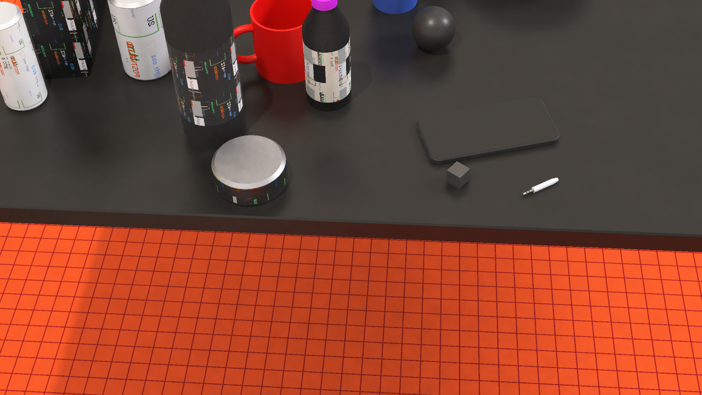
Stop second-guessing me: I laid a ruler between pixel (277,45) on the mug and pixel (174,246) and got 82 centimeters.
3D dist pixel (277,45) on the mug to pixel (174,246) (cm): 82
